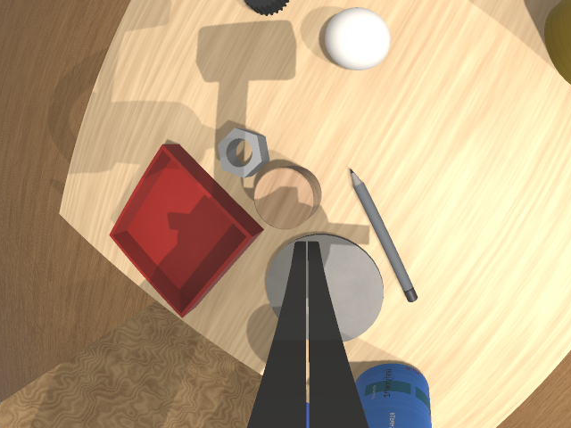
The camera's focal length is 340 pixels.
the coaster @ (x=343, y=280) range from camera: 251 mm
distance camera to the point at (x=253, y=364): 296 mm
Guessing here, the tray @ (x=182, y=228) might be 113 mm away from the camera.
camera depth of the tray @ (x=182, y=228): 287 mm
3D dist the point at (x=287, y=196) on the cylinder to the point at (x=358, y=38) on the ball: 110 mm
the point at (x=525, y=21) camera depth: 177 mm
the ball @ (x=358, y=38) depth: 181 mm
